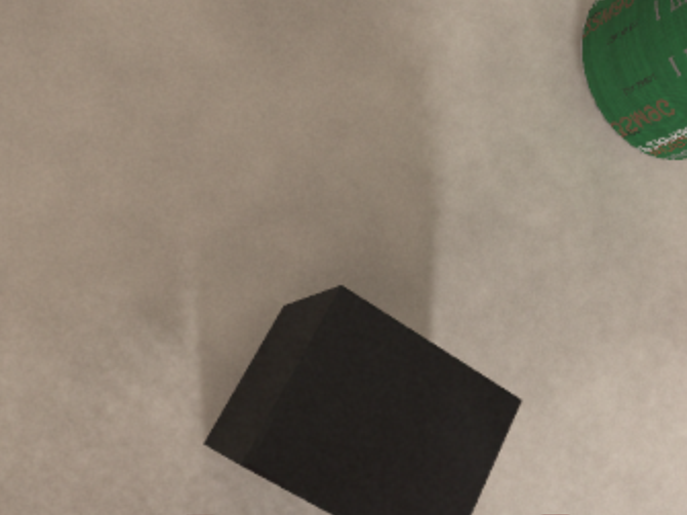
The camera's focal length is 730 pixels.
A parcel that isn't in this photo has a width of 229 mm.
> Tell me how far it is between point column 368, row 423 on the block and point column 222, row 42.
Estimated: 116 mm.
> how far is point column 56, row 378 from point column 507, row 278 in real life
approx 130 mm
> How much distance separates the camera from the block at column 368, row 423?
Approximately 150 mm.
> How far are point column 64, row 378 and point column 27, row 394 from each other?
They're about 9 mm apart.
